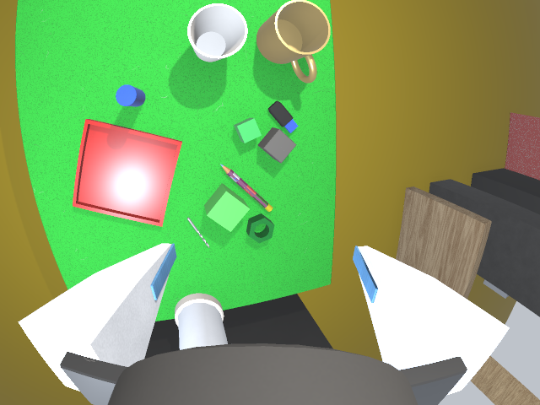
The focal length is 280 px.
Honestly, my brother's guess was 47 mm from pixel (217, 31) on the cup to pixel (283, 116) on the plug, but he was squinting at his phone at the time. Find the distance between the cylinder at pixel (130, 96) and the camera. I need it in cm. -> I'd say 27.1 cm.
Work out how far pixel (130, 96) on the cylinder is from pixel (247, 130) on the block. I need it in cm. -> Straight line: 16.5 cm.
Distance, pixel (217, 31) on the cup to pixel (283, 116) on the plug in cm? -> 15.8 cm or so.
